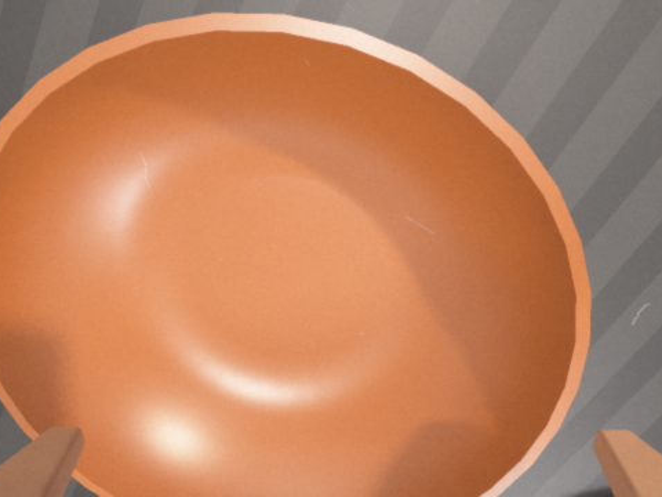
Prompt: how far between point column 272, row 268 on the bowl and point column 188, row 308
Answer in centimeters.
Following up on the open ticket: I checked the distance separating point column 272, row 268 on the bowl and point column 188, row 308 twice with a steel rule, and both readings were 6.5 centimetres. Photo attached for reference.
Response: 6.5 centimetres.

